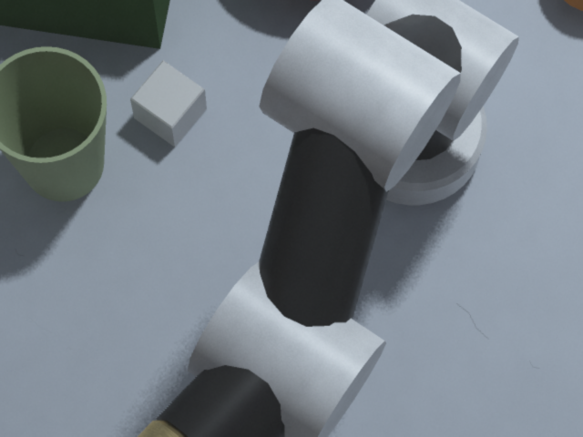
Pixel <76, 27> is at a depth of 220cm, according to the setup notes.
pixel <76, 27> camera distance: 220cm
